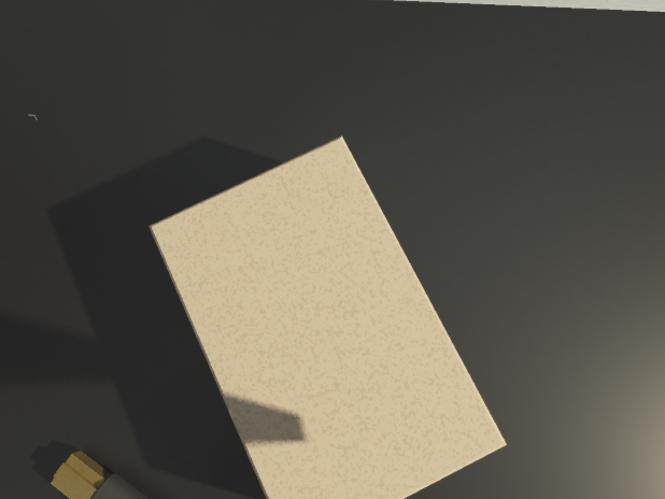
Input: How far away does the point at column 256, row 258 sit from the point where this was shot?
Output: 6.4 inches
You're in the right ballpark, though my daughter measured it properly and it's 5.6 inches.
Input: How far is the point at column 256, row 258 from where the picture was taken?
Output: 5.6 inches
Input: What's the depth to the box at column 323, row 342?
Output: 5.4 inches
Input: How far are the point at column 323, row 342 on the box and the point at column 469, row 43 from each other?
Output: 5 inches
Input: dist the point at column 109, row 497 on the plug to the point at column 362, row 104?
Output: 5.9 inches
